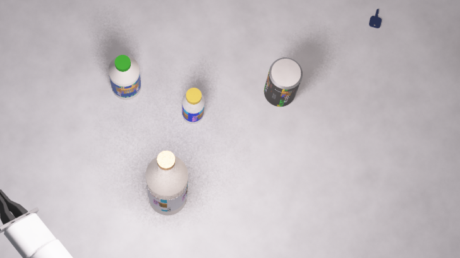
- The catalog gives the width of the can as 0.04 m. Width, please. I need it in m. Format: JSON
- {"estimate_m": 0.04}
